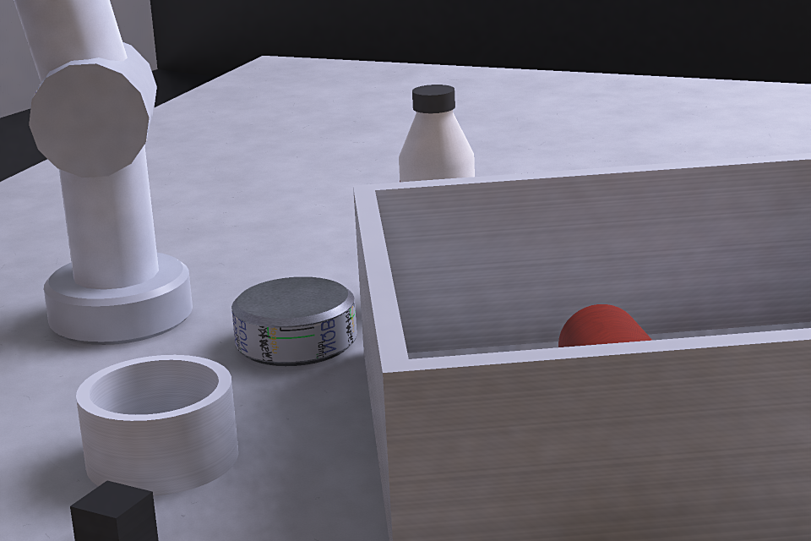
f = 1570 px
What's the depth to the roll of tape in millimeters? 891 millimetres.
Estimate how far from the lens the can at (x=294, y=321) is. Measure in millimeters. 1050 millimetres.
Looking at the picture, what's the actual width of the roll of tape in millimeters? 88 millimetres.
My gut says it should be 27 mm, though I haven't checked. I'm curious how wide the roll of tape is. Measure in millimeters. 88 millimetres.
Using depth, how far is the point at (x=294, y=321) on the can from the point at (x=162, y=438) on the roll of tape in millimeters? 182 millimetres.
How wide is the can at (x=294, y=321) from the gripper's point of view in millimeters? 83 millimetres.
